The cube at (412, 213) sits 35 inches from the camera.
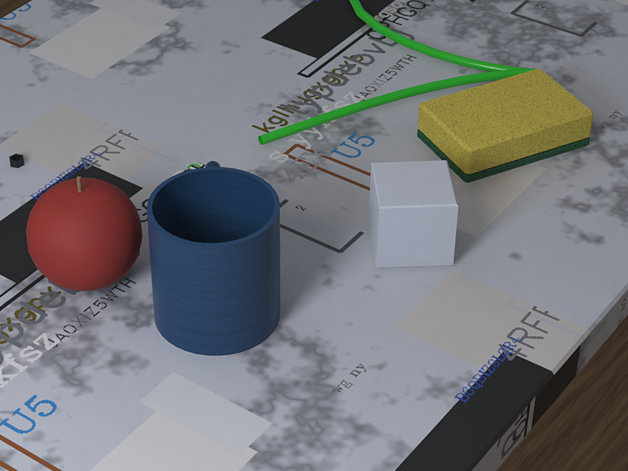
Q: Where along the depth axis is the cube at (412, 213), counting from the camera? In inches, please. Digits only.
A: 35
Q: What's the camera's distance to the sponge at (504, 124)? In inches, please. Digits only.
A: 38.7
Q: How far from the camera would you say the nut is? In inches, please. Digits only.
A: 39.6
